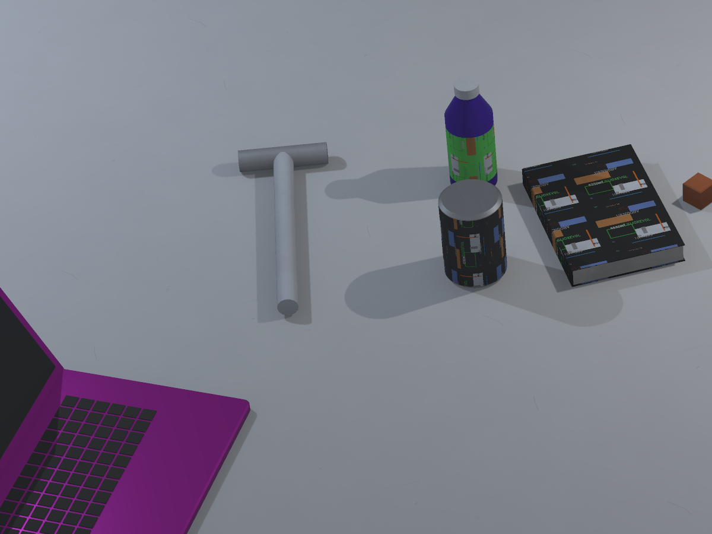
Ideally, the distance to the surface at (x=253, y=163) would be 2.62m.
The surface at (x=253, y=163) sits 3.42m from the camera.
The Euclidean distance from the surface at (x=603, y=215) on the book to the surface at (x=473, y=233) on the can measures 0.19m.
